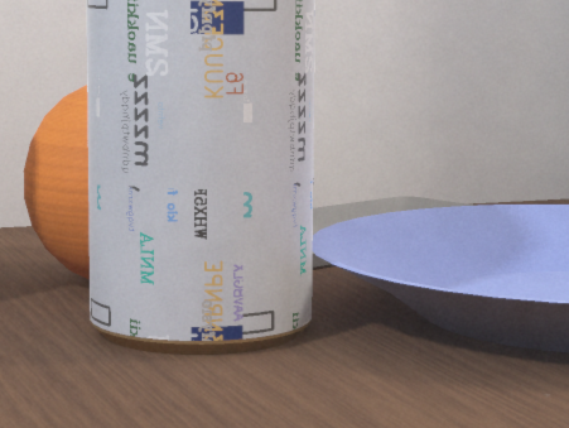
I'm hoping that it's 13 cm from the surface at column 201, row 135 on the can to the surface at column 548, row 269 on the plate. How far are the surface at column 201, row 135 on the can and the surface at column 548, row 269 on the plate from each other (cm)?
17.2
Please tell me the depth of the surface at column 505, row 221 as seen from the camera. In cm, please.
58.3
